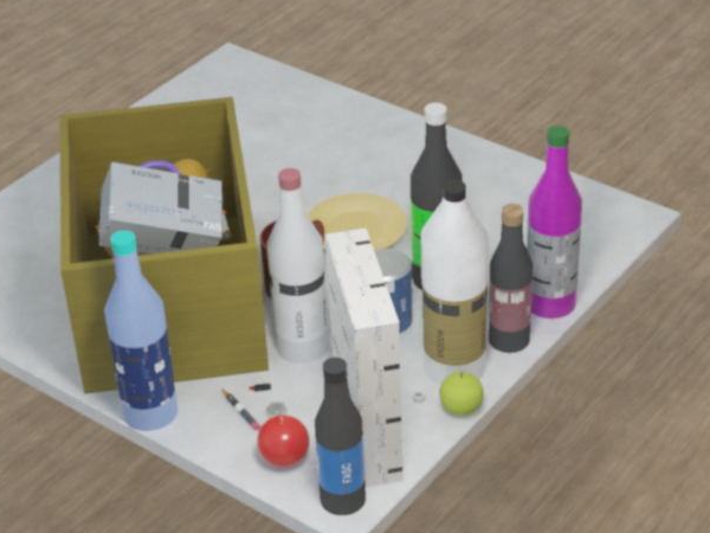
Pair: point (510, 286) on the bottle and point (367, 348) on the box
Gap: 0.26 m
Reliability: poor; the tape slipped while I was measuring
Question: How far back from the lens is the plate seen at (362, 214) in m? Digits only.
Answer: 2.58

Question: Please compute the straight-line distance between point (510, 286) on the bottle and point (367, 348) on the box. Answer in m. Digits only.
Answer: 0.34

